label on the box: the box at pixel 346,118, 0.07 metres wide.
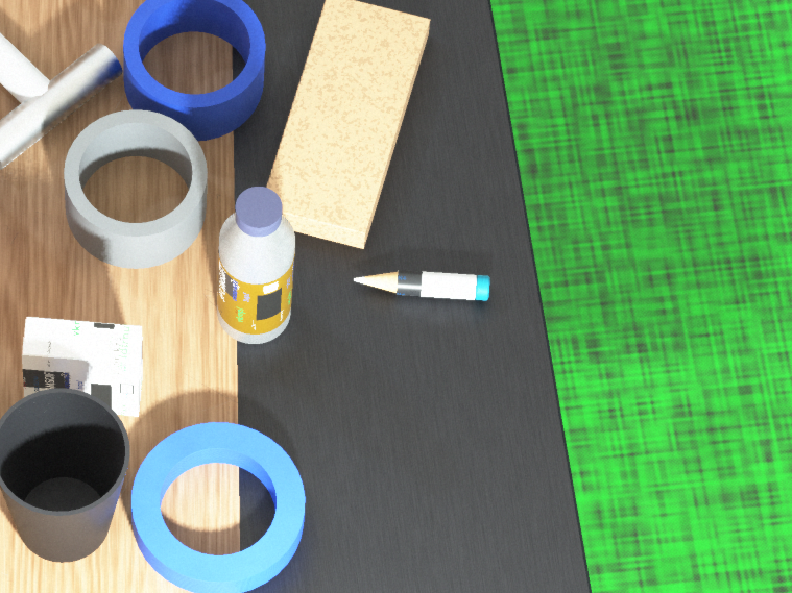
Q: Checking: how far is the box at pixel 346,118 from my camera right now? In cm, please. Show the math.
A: Real span ≈ 7.0 cm (from the question)
Edge pixels: (292, 104), (397, 135)
Span in the image = √((397 − 292)² + (135 − 104)²) = 109 px
Focal length ≈ 4240 px
Distance from the camera = focal length × real span / span in the image = 4240 × 7.0 / 109 = 272.3 cm
